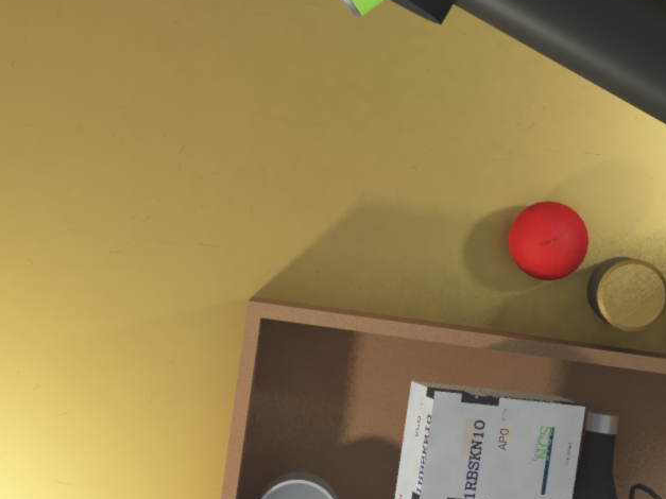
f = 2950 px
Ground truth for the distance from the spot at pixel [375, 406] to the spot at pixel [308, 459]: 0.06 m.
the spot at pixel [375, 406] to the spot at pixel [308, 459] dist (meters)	0.06
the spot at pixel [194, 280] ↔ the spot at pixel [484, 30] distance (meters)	0.27
